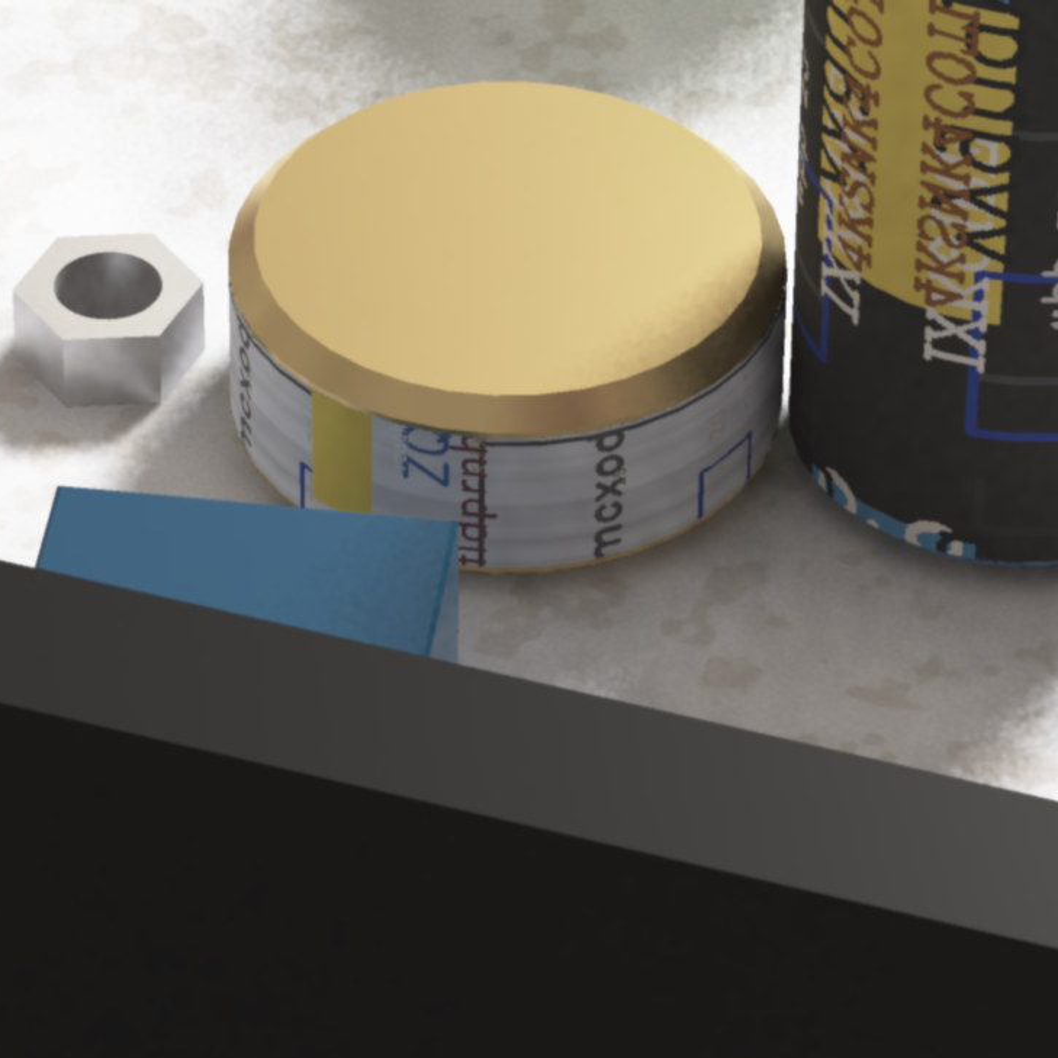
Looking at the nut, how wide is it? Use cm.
2.9 centimeters
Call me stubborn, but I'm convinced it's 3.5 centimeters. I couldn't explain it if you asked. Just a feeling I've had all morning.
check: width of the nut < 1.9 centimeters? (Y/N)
N
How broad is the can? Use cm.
8.4 centimeters
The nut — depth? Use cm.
118 centimeters
